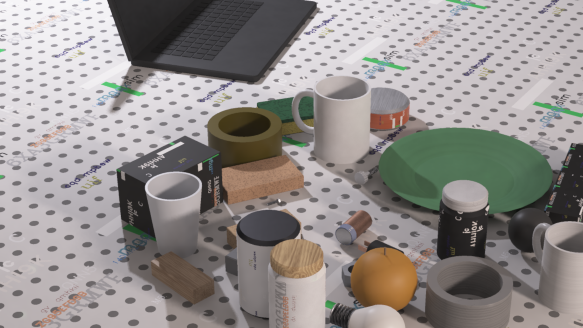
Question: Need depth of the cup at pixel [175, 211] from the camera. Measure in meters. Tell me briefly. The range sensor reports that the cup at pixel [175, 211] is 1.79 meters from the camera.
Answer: From what you told me, 1.79 meters.

